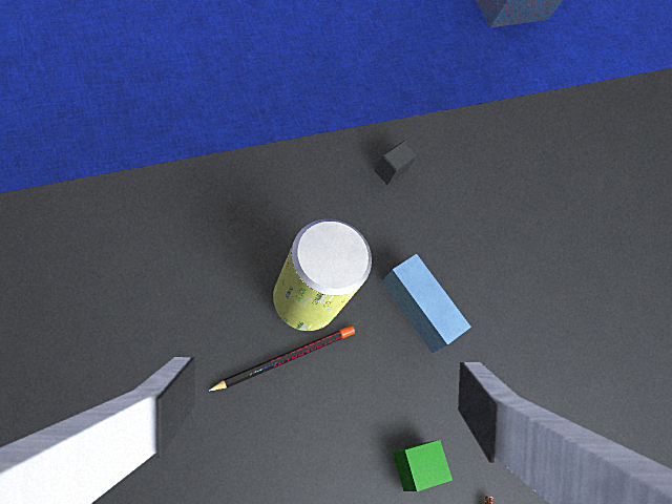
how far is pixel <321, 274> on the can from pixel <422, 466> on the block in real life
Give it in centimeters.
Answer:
Around 19.6 cm.
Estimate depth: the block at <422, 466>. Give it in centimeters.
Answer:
49.5 cm from the camera.
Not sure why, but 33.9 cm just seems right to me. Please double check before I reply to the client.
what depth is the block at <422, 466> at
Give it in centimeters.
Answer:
Approximately 49.5 cm.
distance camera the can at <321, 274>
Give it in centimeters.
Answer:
Roughly 44.5 cm from the viewpoint.
